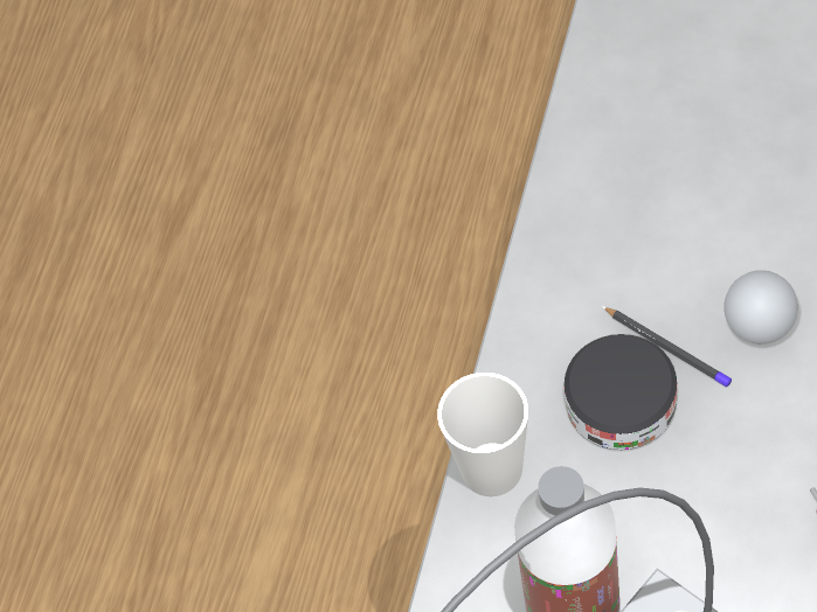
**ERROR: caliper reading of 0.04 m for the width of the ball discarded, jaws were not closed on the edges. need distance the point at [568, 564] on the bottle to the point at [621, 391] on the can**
0.22 m

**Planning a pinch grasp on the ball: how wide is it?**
0.05 m

